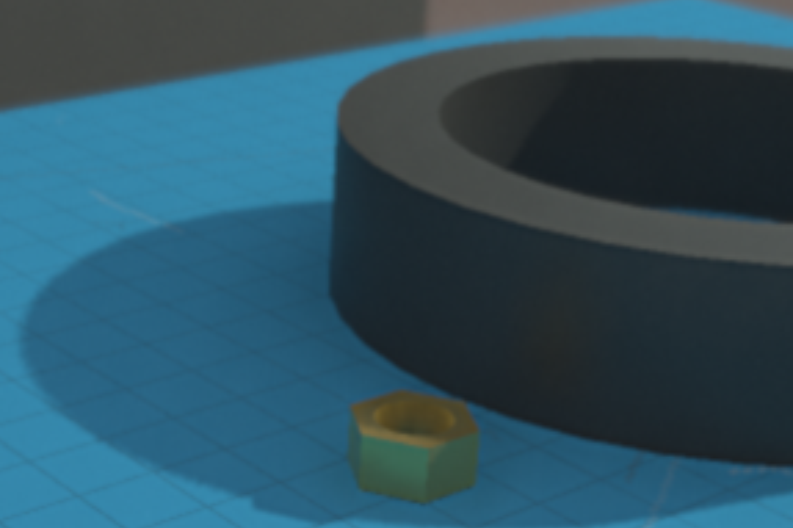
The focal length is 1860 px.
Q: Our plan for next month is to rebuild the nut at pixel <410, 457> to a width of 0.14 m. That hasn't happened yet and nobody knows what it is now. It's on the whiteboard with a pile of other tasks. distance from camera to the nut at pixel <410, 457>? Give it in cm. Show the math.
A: Actual size ≈ 1.4 cm
Endpoints: (349, 446), (476, 446)
Size in pixels = 476 - 349 = 127 px
Distance = focal length · actual size / size in pixels = 1860 · 1.4 / 127 = 20.5 cm
